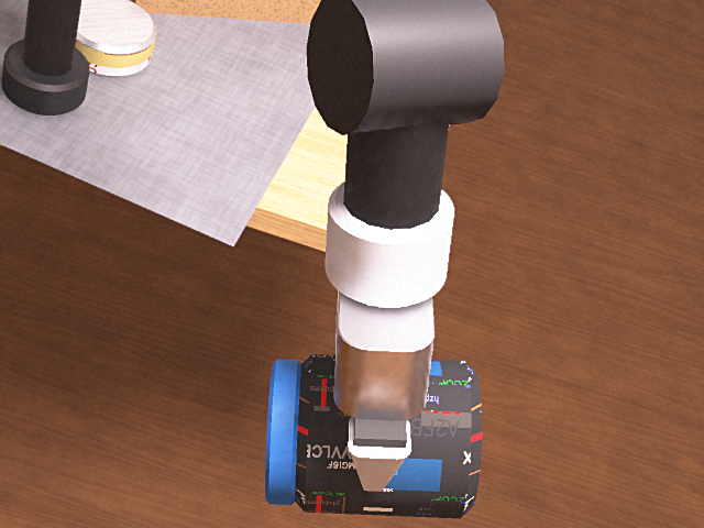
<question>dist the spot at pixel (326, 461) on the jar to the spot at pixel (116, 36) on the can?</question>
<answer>63.6 cm</answer>
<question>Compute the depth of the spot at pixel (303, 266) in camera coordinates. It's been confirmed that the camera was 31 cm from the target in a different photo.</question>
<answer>194.6 cm</answer>
